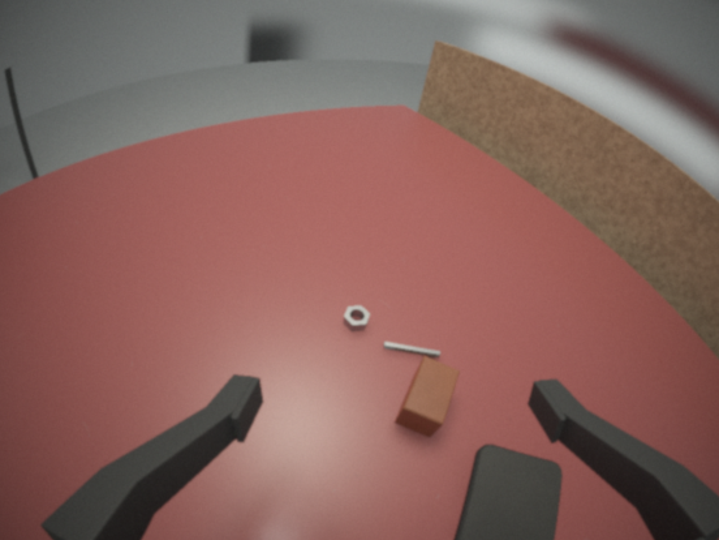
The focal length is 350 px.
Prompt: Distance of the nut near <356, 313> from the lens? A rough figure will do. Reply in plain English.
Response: 29 centimeters, roughly.

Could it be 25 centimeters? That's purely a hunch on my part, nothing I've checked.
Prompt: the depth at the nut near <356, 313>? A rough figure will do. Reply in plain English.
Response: 29 centimeters from the camera.

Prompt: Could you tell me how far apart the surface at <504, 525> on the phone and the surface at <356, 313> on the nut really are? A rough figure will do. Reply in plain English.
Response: I'd say 21 centimeters.

